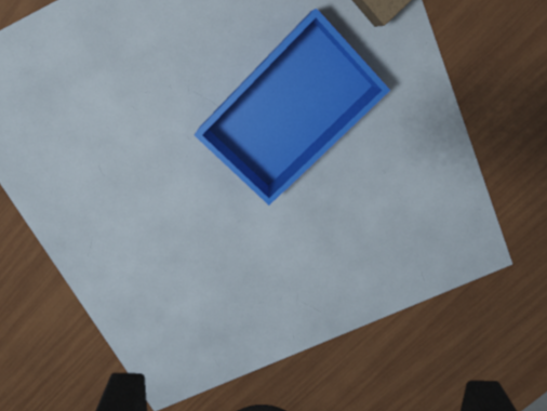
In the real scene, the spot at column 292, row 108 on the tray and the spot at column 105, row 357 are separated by 30.8 cm, point to point.
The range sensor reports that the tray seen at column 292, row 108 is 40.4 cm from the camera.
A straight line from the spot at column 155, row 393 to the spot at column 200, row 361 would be 6.1 cm long.
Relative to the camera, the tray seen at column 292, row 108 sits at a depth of 40.4 cm.
